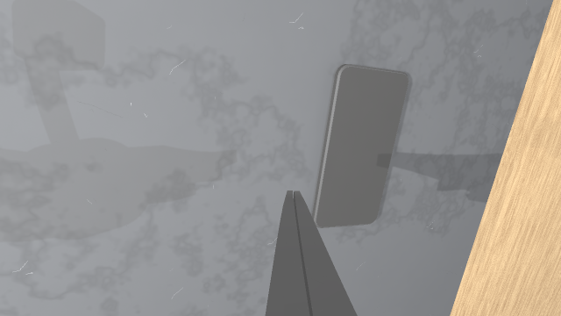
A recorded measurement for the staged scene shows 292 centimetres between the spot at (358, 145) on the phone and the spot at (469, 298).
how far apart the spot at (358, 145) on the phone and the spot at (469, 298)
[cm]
292
